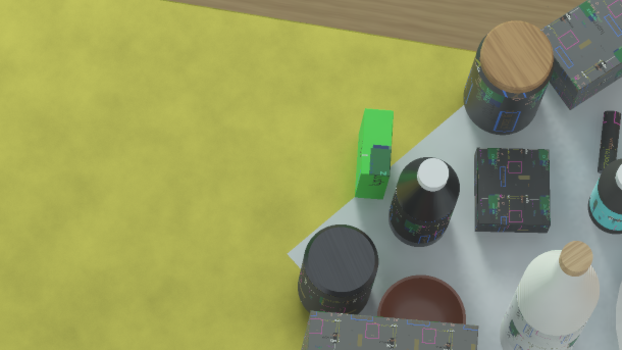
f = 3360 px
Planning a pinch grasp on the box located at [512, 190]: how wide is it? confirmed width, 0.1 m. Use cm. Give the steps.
True size = 10.0 cm, as given
Answer: 10.0 cm
